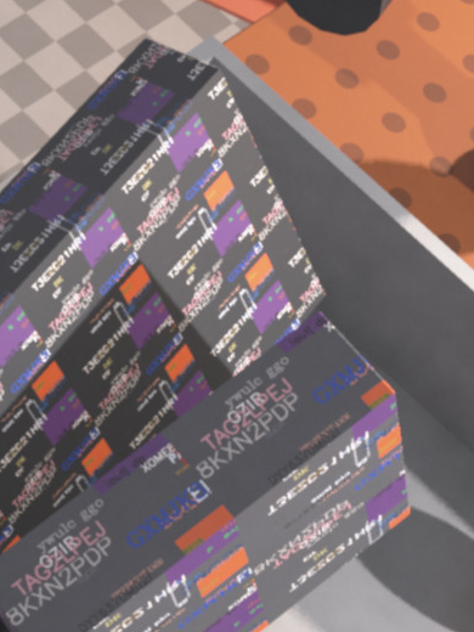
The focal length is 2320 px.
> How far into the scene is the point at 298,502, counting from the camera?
around 115.8 cm
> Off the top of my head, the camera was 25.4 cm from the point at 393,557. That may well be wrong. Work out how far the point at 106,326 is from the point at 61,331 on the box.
around 3.2 cm
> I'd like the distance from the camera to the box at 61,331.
around 116.8 cm
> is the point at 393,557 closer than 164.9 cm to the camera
yes
